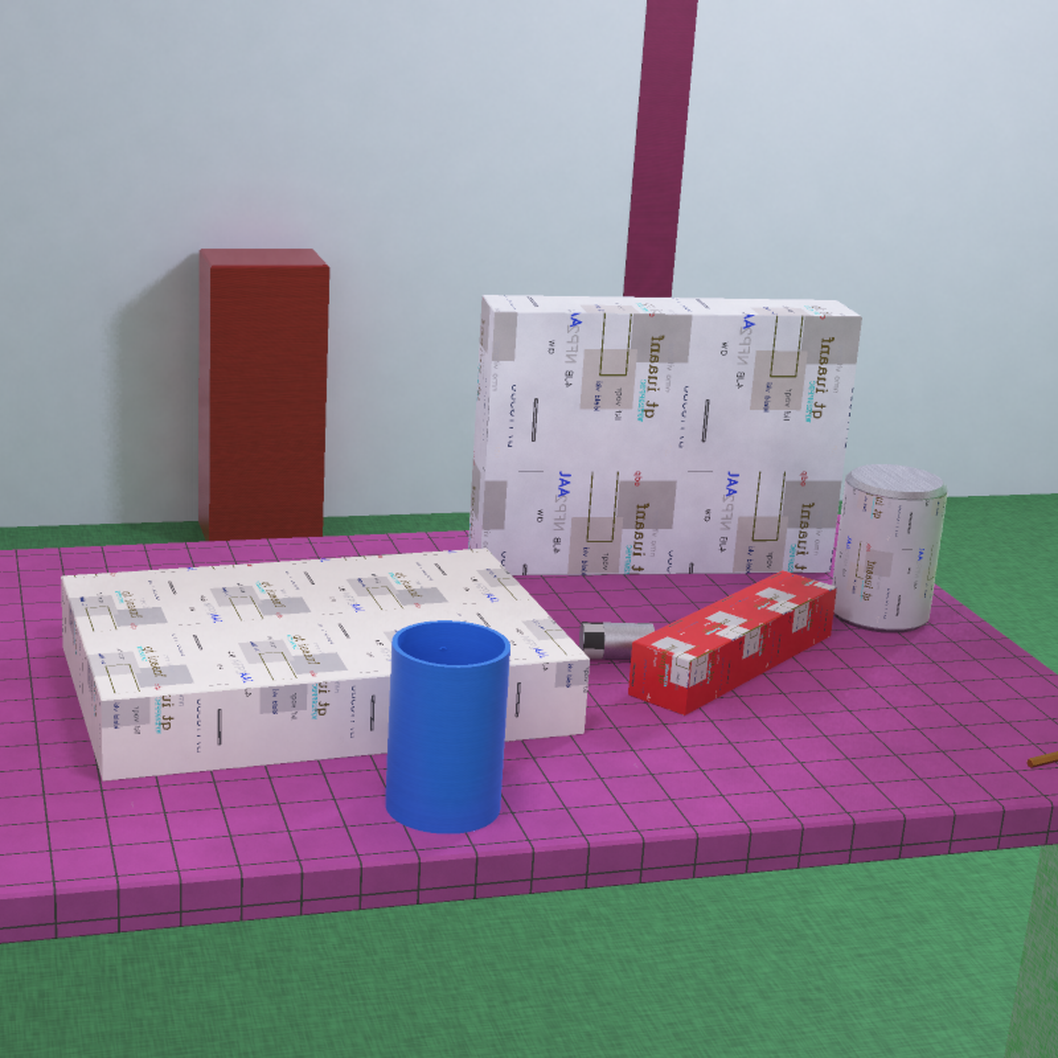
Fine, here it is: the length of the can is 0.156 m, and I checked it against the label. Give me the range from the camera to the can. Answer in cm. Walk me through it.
Actual size: about 15.6 cm, as given
Edges: (875, 631), (899, 465)
Size in pixels = sqrt((899 - 875)^2 + (631 - 465)^2) = 168 px
Focal length: about 1860 px
Distance from the camera = focal length * actual size / size in pixels = 1860 * 15.6 / 168 = 172.7 cm
